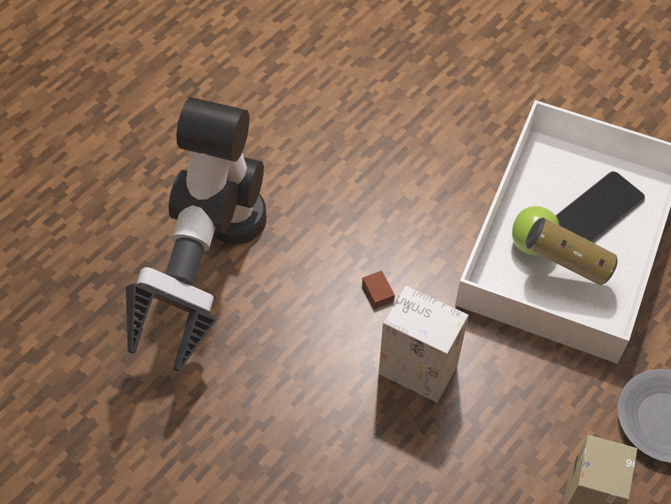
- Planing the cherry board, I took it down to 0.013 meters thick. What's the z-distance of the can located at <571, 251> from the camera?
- 1.65 meters.
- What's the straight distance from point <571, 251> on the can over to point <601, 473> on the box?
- 0.36 meters.
